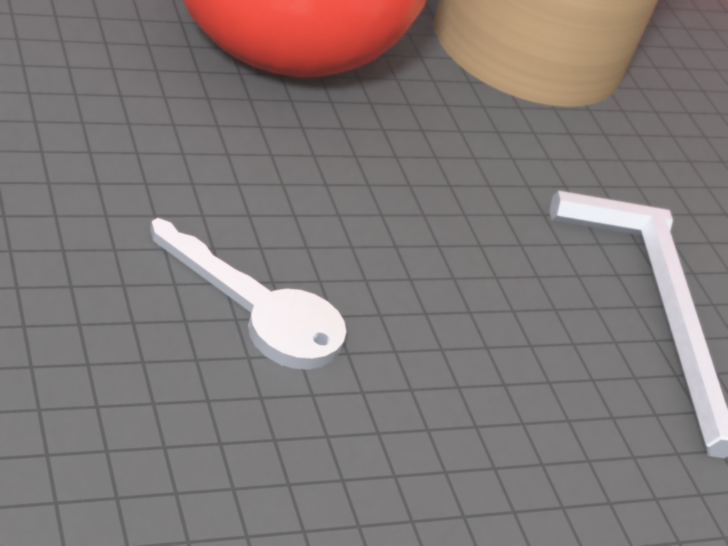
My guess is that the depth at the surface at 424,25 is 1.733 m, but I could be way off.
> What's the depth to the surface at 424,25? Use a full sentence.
The camera sees the surface at 424,25 at a depth of 0.428 m.
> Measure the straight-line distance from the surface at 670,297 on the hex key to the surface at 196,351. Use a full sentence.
The distance from the surface at 670,297 on the hex key to the surface at 196,351 is 0.122 m.
